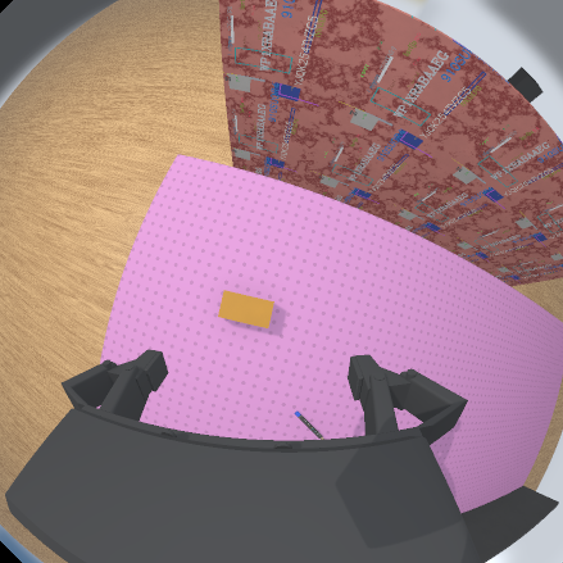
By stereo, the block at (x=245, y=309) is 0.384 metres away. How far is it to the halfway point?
0.192 metres

